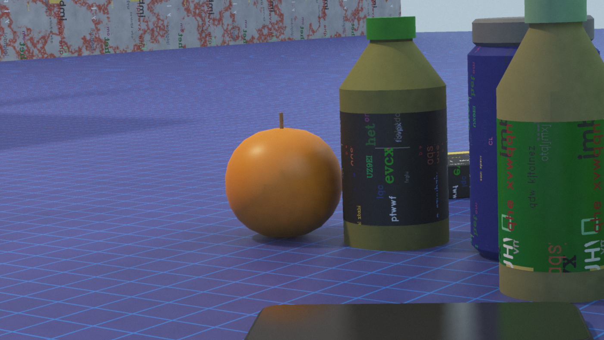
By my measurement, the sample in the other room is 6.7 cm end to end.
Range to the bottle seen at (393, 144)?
74 cm
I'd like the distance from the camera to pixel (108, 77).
287 cm
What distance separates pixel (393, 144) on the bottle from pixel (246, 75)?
201 cm
